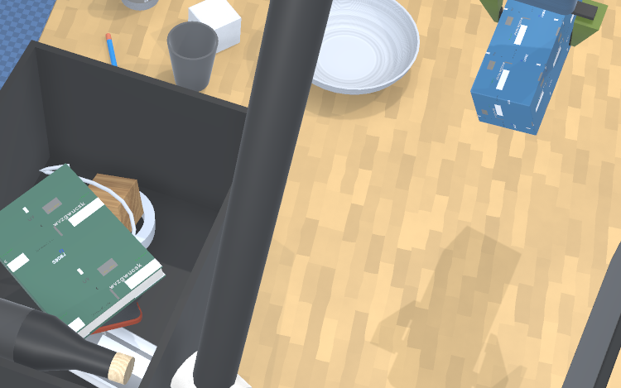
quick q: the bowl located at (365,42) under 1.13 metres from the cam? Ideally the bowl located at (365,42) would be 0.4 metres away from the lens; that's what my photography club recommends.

no

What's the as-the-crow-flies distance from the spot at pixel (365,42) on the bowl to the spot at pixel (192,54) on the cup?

0.25 metres

